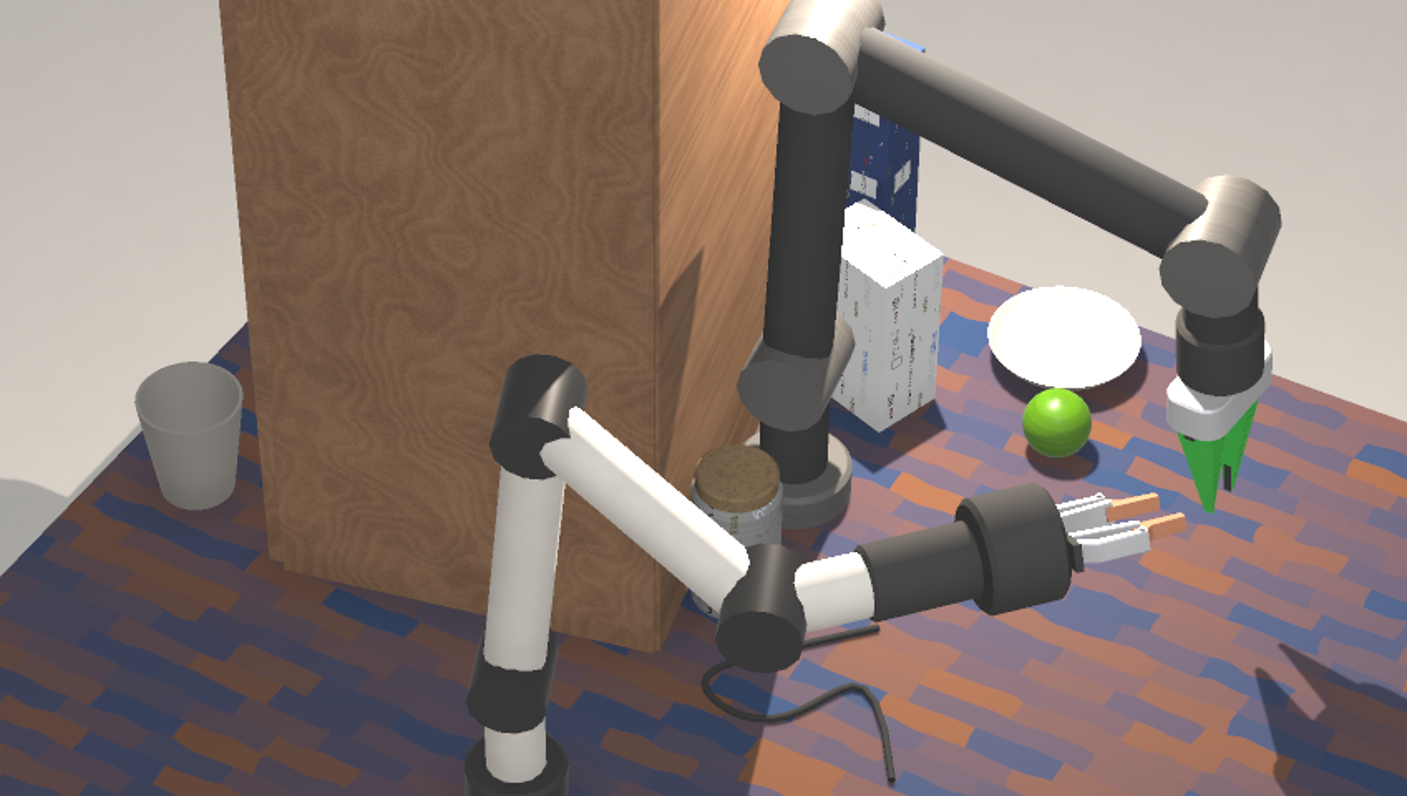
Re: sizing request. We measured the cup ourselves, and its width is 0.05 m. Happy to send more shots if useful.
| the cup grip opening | 0.05 m. |
